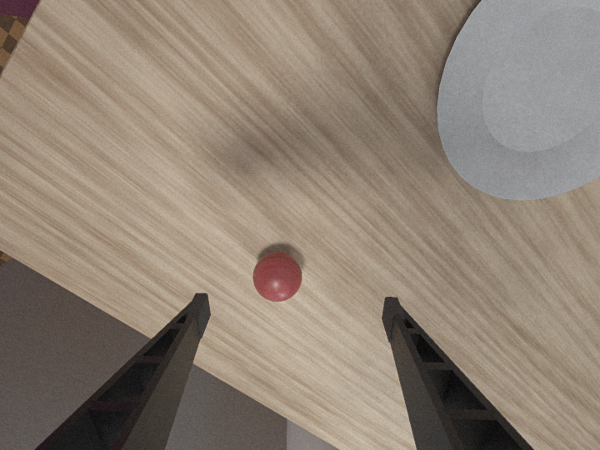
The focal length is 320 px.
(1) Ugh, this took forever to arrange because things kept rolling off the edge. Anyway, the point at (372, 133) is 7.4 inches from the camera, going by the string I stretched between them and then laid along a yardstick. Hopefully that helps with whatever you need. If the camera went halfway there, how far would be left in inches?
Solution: It works out to 3.7 inches.
